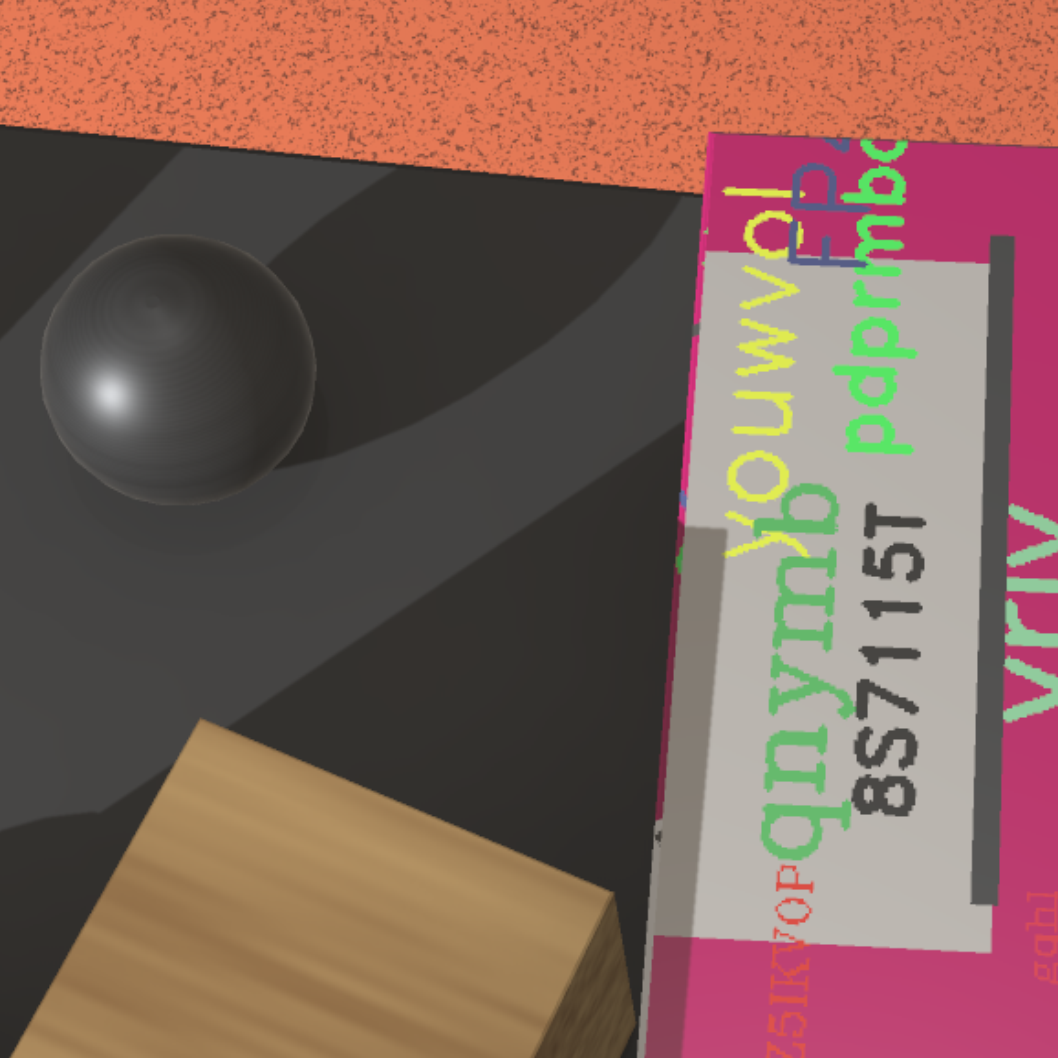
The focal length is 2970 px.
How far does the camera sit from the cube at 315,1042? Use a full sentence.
The distance between the lens and the cube at 315,1042 is 31.6 cm.

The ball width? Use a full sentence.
The physical width of the ball comes out to 3.5 cm.

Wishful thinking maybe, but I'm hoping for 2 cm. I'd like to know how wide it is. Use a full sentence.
The ball measures 3.5 cm across.

